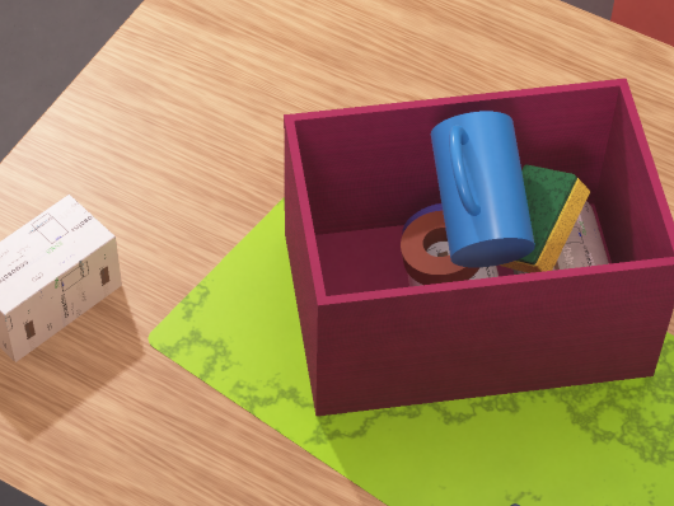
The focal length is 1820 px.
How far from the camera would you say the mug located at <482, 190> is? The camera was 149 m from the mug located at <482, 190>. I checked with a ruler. It looks closer to 149 cm, so I'd double-check that 149 m.
